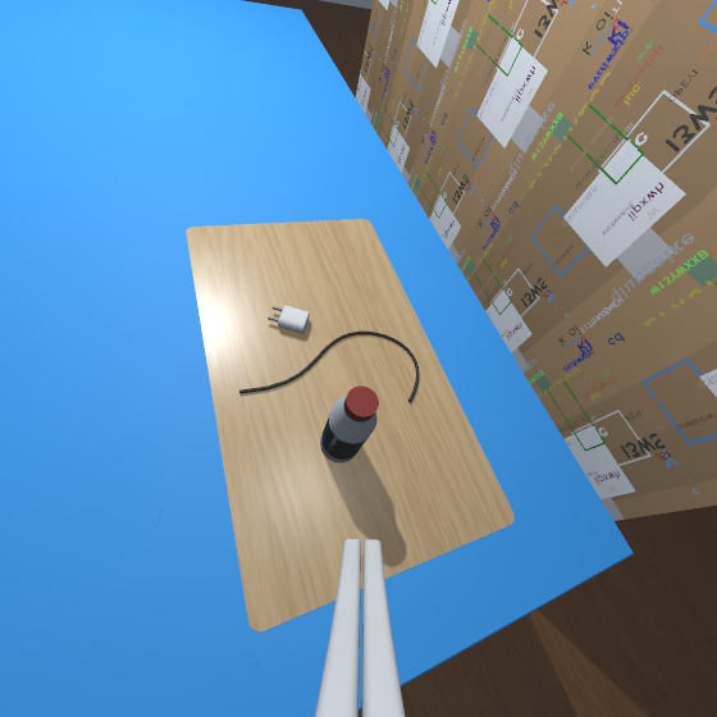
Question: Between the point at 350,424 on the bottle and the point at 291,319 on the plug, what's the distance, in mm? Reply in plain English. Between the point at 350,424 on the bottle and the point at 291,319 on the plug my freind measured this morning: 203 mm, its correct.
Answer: Measured in 3D, the distance from the point at 350,424 on the bottle to the point at 291,319 on the plug is 203 mm.

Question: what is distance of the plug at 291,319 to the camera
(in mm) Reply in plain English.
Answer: The plug at 291,319 has a depth from the camera of 475 mm.

